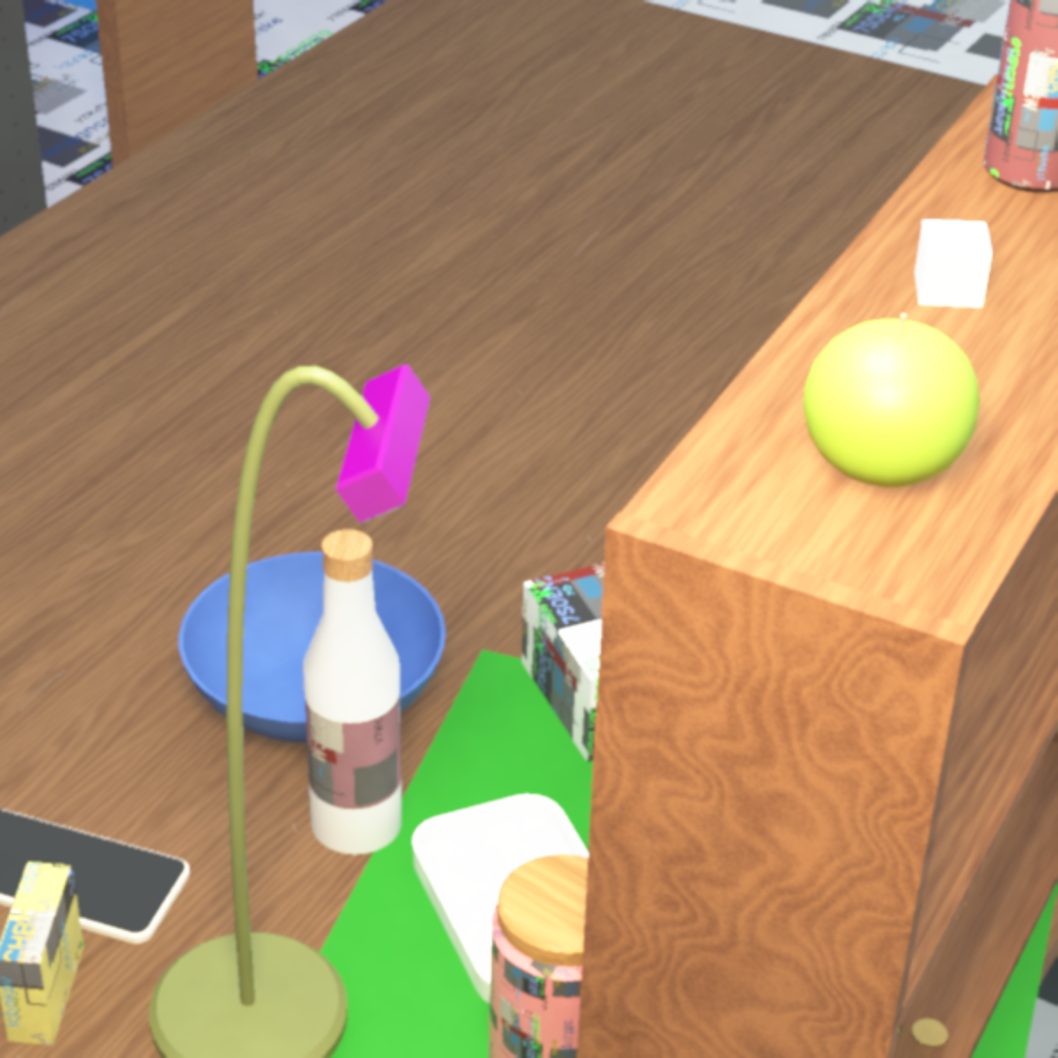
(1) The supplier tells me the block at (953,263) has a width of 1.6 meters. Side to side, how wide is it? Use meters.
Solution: 1.6 meters can't be right. It looks like about 0.033 meters.
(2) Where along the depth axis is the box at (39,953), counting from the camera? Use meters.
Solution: Approx. 1.272 meters
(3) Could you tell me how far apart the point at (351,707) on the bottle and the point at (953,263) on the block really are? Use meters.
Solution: Approx. 0.482 meters
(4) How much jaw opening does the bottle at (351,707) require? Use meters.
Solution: Approx. 0.057 meters
